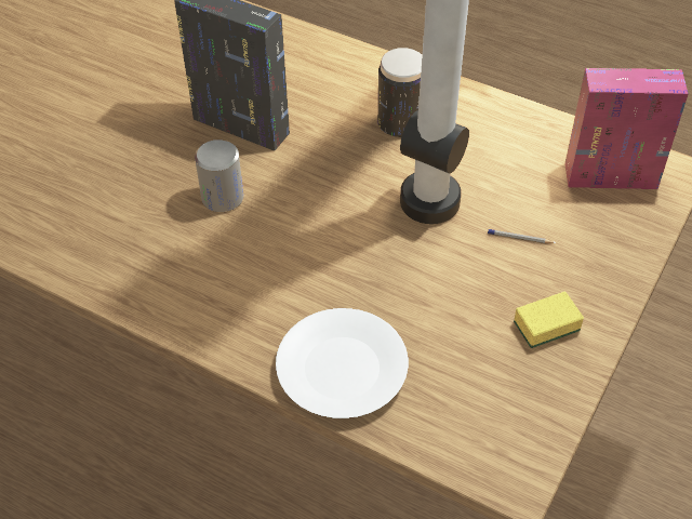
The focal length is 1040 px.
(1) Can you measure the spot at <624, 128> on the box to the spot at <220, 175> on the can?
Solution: The distance from the spot at <624, 128> on the box to the spot at <220, 175> on the can is 0.68 m.
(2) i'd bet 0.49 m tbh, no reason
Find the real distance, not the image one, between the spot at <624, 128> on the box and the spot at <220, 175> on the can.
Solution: In the real scene, the spot at <624, 128> on the box and the spot at <220, 175> on the can are separated by 0.68 m, point to point.
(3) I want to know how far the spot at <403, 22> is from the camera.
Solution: The z-distance from the camera to the spot at <403, 22> is 3.56 m.
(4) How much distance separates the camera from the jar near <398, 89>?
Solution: The depth of the jar near <398, 89> is 1.84 m.
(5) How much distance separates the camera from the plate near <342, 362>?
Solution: Along the camera's viewing axis, the plate near <342, 362> is 1.61 m out.
